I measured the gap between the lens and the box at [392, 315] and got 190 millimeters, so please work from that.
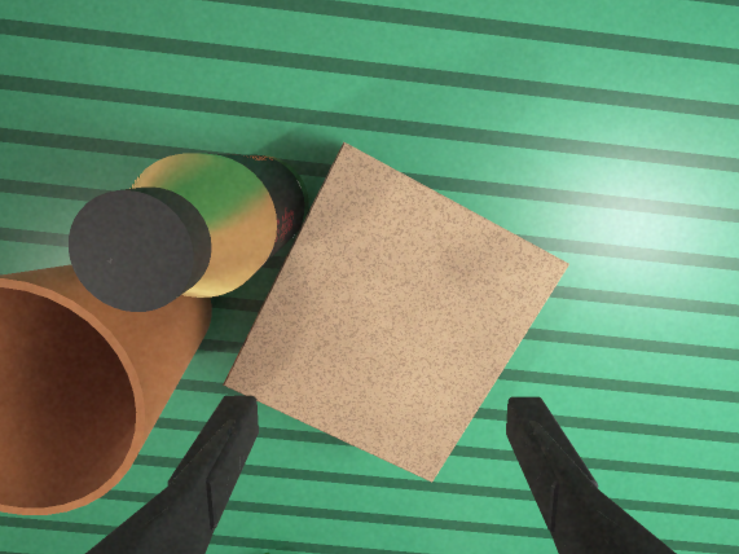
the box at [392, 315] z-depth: 190 millimeters.
